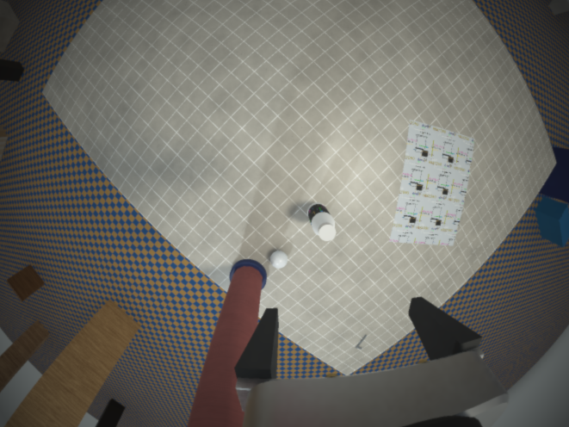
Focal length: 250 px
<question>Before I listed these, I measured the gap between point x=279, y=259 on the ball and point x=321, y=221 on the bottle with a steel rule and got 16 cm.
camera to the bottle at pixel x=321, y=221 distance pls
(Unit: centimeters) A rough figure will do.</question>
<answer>The bottle at pixel x=321, y=221 sits 46 cm from the camera.</answer>
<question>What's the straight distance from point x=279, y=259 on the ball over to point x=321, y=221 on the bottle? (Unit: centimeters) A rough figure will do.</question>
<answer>A string stretched from point x=279, y=259 on the ball to point x=321, y=221 on the bottle would measure 16 cm.</answer>
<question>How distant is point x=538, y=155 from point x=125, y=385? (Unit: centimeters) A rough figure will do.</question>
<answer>Straight-line distance, point x=125, y=385 to point x=538, y=155: 343 cm.</answer>
